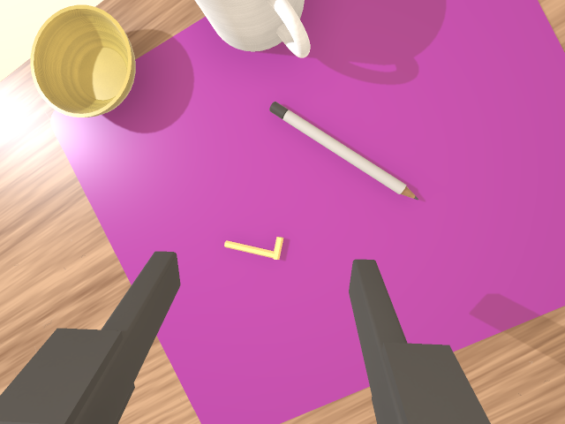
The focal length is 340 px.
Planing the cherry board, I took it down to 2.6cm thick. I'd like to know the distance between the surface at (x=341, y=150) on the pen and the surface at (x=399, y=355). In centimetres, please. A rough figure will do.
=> 20cm
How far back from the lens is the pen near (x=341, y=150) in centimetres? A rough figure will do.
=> 28cm
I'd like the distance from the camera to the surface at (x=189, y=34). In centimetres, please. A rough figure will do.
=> 30cm
